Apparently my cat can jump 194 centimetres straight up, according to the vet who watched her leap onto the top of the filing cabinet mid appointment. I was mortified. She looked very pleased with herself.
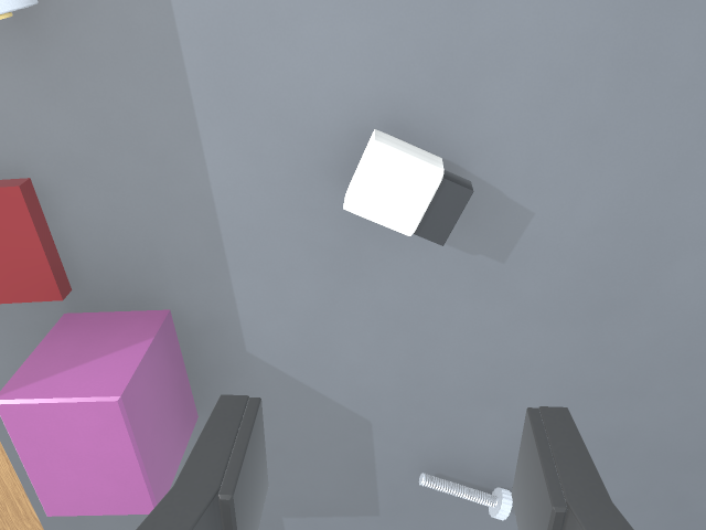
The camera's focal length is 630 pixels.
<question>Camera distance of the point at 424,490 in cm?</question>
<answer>32 centimetres</answer>
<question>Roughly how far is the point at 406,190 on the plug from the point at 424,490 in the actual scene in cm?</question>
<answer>17 centimetres</answer>
